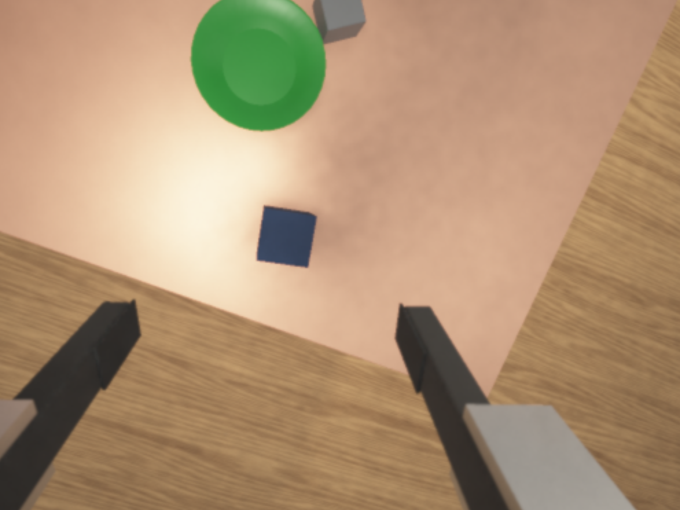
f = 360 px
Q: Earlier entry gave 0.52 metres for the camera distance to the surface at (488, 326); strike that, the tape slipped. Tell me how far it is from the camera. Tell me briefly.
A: Looks like 0.573 metres.
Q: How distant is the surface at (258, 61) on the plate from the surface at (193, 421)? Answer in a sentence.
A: My estimate is 1.193 metres.
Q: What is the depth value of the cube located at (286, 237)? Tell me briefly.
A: Looks like 0.416 metres.
